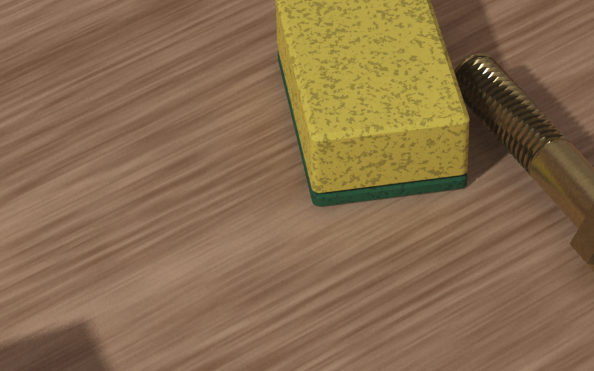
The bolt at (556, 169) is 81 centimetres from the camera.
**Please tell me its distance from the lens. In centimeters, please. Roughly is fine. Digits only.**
81

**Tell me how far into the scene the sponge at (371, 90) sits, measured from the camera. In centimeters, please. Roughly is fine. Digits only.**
83

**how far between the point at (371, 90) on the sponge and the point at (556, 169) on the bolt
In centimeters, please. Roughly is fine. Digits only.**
7

